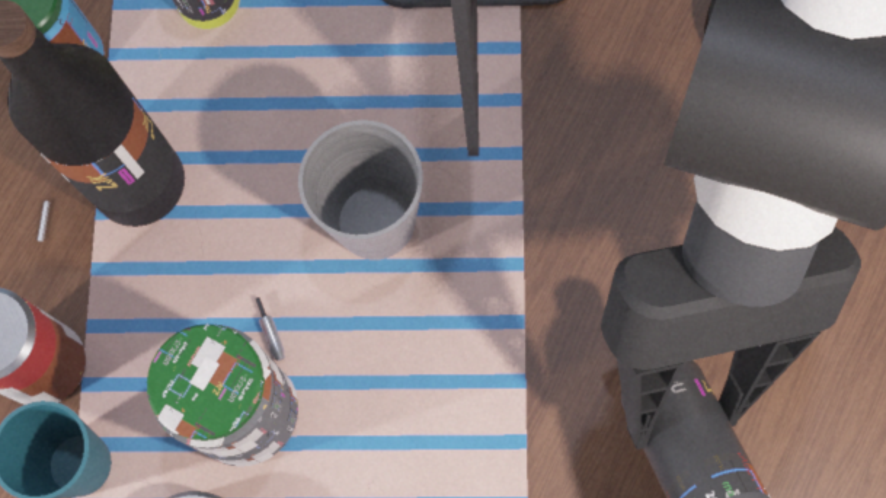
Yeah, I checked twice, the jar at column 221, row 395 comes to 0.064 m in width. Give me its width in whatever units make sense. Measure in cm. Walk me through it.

True size = 6.4 cm (from the question)
No estimate is needed, so the answer is 6.4 cm.
